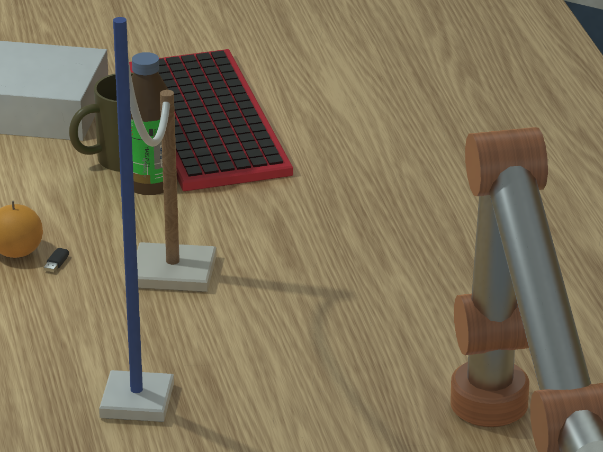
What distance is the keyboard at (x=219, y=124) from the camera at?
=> 2.97 m.
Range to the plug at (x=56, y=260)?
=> 2.73 m.
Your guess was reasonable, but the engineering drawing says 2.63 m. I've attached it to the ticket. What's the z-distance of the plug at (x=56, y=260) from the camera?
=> 2.63 m.
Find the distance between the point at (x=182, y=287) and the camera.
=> 2.59 m.
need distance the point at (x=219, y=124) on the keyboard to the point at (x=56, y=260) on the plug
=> 0.32 m.
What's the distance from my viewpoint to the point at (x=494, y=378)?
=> 2.38 m.
